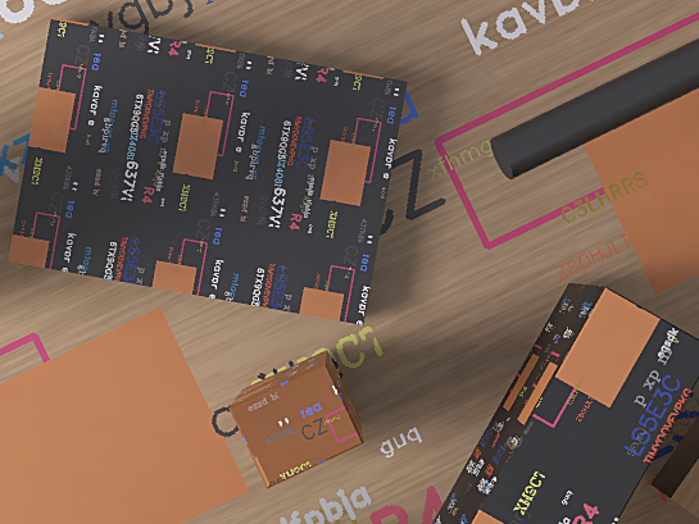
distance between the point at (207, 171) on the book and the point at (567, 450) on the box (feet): 0.9
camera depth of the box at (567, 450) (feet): 4.1
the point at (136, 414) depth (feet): 4.8
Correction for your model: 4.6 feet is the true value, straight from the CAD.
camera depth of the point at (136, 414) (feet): 4.6
